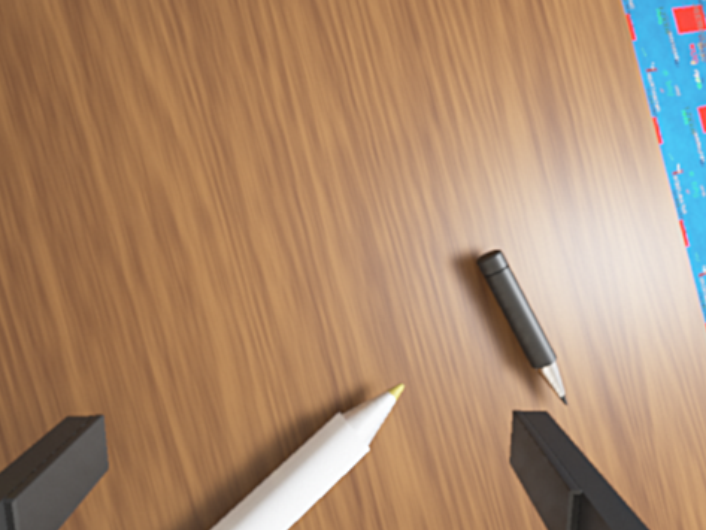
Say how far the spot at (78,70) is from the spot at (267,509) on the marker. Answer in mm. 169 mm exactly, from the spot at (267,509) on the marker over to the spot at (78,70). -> 169 mm
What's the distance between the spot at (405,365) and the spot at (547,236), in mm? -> about 95 mm
